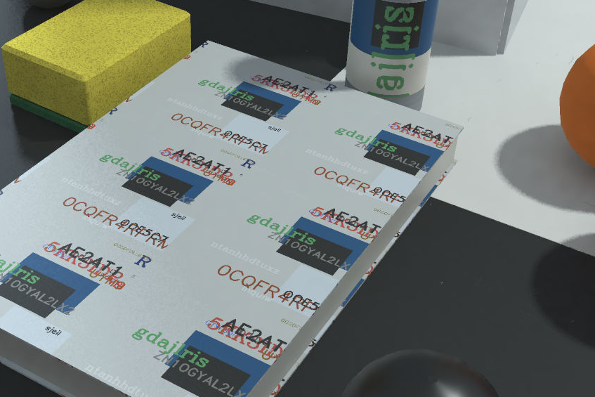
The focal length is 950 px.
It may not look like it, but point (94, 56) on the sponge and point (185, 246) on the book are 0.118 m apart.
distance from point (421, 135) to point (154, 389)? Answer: 0.168 m.
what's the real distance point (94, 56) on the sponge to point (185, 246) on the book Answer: 0.118 m.
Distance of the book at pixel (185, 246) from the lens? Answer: 0.33 m.
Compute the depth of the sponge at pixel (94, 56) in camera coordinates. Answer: 0.405 m.
